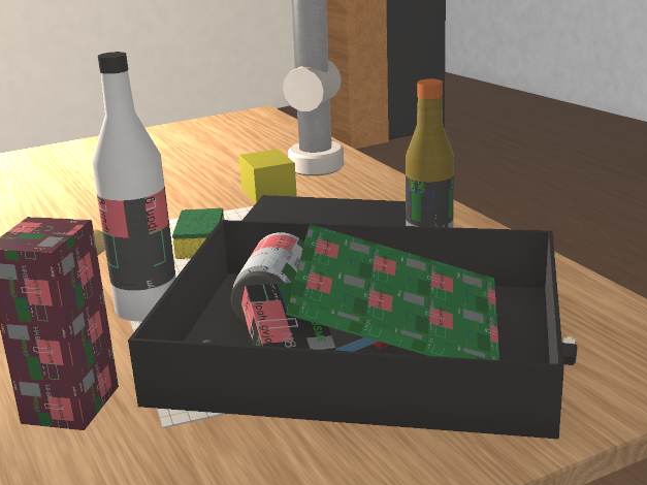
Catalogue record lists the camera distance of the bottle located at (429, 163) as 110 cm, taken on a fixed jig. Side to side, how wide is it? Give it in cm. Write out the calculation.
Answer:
Depth ≈ 110.0 cm (from the question)
Endpoints: (407, 153), (452, 153)
Apparent size = 452 − 407 = 45 px
Focal length ≈ 910 px
Real size = depth × apparent size ÷ focal length = 110.0 × 45 ÷ 910 = 5.4 cm
